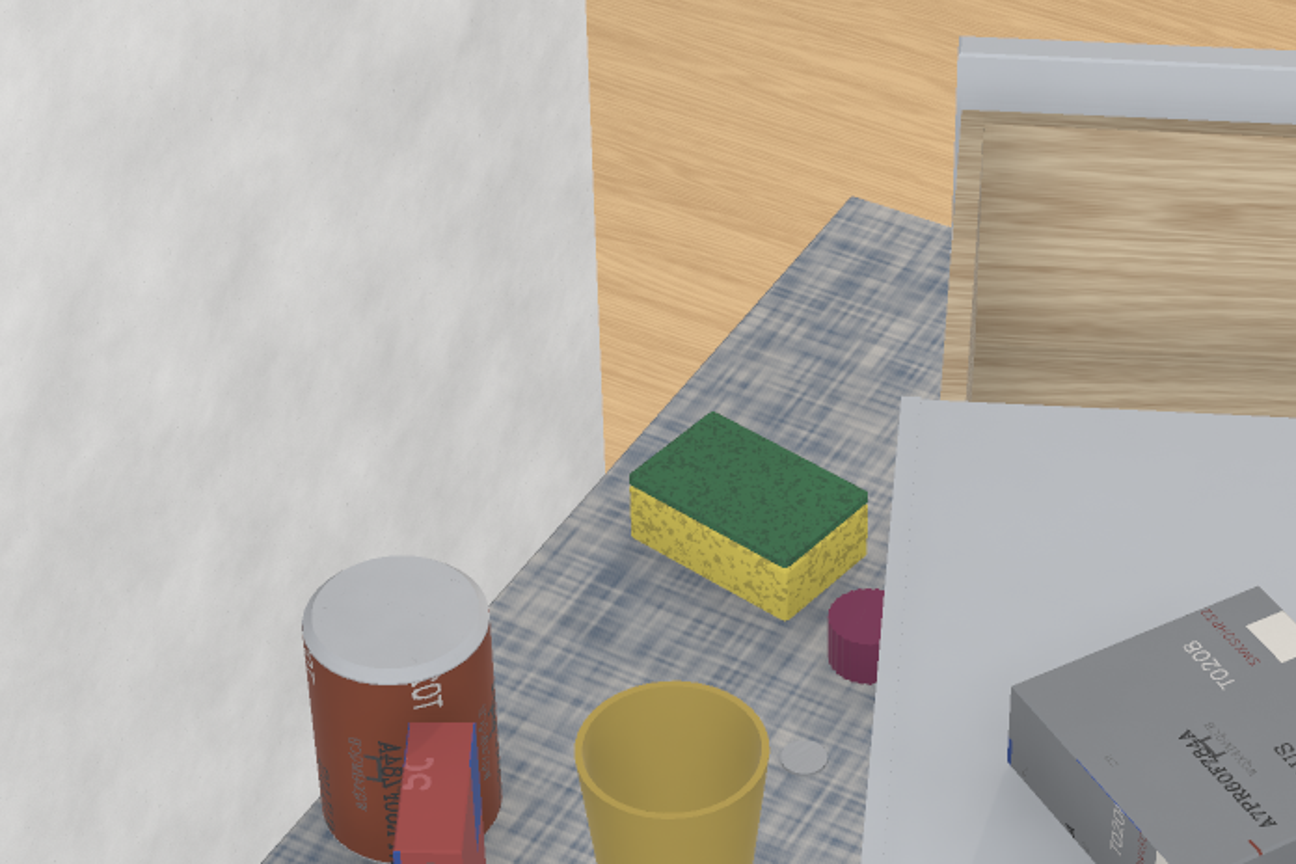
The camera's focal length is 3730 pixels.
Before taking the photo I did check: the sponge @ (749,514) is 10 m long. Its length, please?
About 10 cm, going by the photo. Is 10 m a typo?
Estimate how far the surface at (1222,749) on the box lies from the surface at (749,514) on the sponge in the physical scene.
~68 cm
